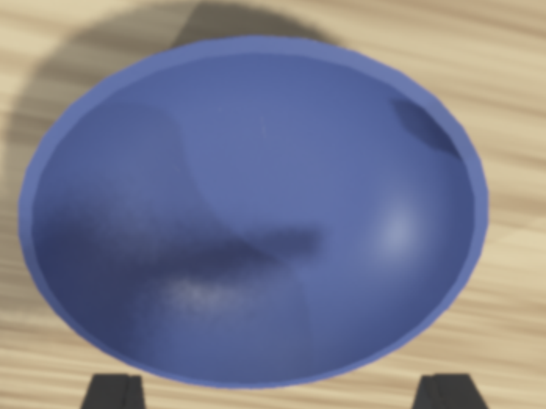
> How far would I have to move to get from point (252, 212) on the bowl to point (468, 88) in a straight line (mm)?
62 mm
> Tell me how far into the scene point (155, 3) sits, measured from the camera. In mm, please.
115 mm
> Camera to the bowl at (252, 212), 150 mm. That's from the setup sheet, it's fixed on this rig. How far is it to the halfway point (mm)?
75 mm
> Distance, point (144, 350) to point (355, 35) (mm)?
102 mm
